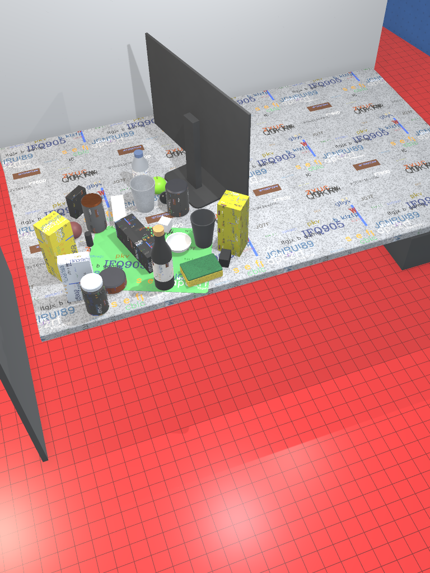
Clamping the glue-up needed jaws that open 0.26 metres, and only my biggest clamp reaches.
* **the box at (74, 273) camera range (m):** 1.78
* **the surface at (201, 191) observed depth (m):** 2.16
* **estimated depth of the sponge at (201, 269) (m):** 1.9
